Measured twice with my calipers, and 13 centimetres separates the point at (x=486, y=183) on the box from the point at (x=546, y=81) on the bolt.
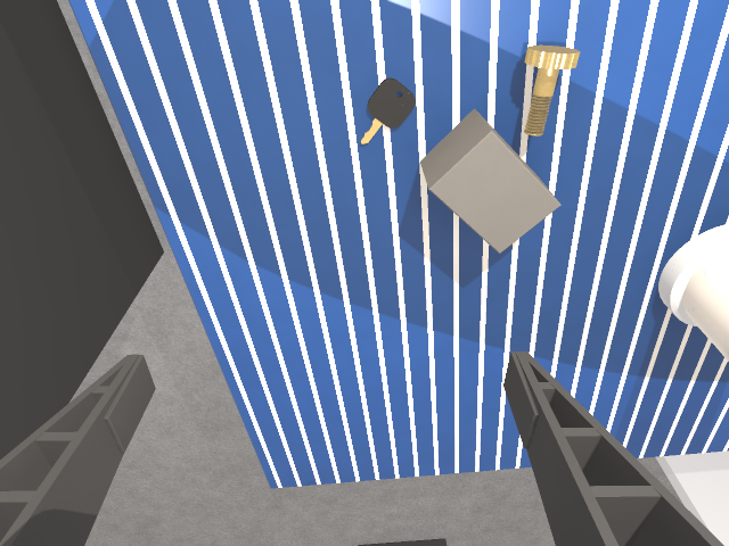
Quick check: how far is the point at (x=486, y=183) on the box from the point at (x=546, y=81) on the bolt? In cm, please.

13 centimetres

